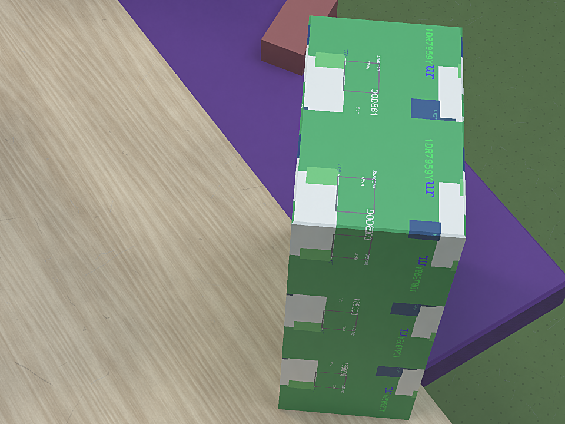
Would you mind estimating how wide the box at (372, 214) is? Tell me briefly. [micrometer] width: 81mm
It's 81mm.
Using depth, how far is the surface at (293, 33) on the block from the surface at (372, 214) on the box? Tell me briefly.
351mm
